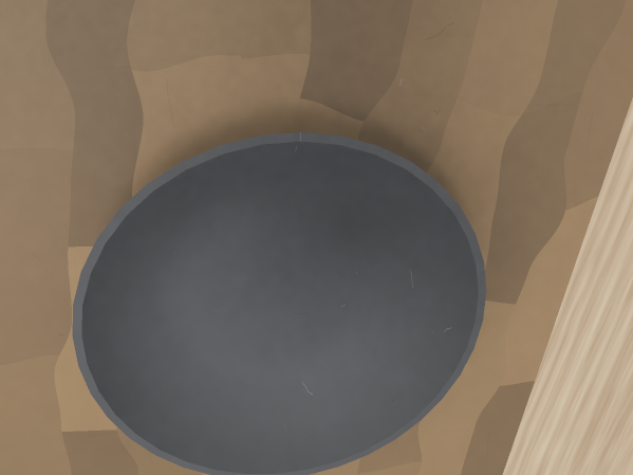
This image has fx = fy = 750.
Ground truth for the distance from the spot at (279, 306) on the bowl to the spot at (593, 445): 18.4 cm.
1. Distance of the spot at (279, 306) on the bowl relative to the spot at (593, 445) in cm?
18.4
